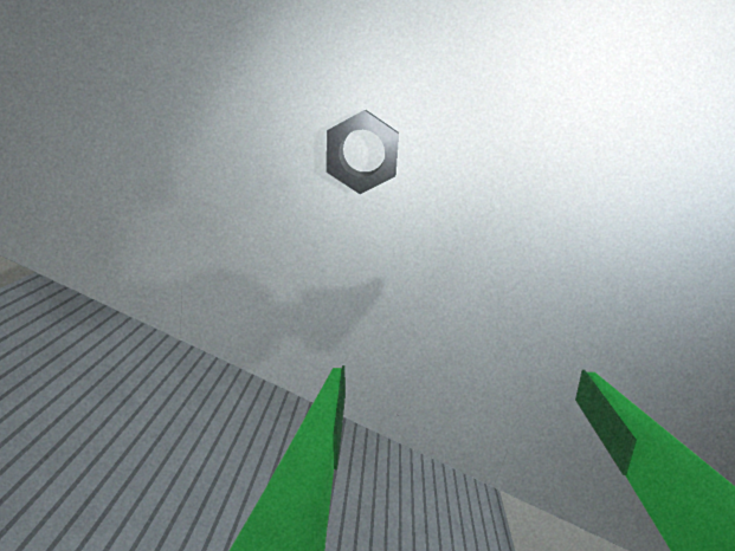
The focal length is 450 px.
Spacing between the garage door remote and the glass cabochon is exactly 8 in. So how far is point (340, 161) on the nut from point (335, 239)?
2.1 in

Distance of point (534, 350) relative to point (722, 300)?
4.6 in

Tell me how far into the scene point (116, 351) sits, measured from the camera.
28.9 in

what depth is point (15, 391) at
23.4 in

